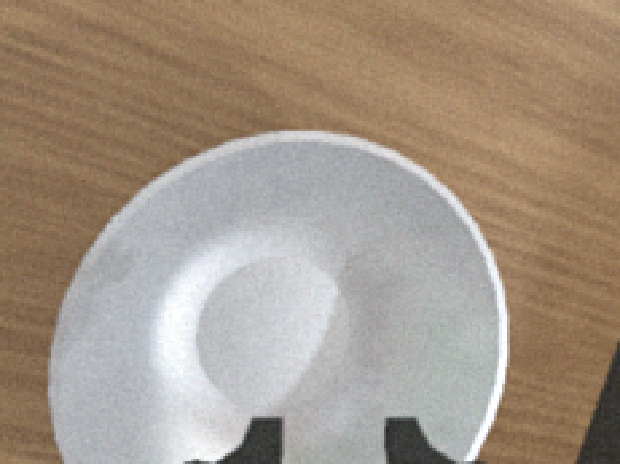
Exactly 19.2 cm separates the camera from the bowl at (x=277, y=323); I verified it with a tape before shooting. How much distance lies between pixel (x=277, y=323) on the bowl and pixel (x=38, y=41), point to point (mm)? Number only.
115
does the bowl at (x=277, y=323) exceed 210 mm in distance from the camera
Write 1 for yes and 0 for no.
0
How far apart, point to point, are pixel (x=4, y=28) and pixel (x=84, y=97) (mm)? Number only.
27
